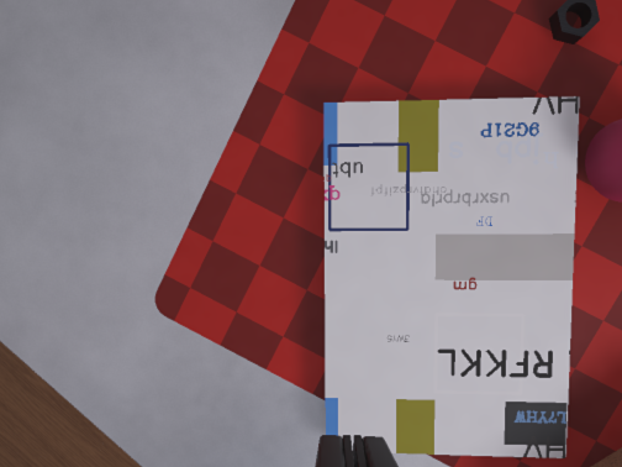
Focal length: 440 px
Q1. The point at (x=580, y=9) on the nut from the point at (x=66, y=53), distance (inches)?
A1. Roughly 11.2 inches.

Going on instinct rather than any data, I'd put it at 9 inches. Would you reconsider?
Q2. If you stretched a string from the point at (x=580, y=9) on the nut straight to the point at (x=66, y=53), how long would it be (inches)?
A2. About 11.2 inches, straight-line.

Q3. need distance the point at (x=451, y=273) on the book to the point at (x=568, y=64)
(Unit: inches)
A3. The distance is about 5.1 inches.

